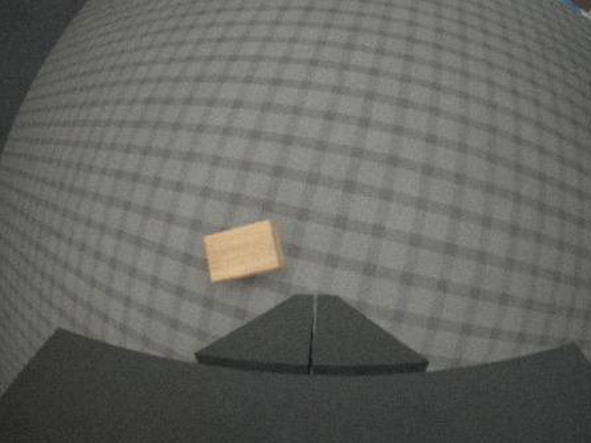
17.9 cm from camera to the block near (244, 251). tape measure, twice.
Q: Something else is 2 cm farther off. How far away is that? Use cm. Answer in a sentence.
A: It works out to 19.9 cm.
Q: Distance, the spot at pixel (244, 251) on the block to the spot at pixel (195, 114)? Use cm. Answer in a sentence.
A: From the spot at pixel (244, 251) on the block to the spot at pixel (195, 114) it is 14.2 cm.
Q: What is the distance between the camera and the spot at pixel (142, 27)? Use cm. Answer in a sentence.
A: Along the camera's viewing axis, the spot at pixel (142, 27) is 28.7 cm out.
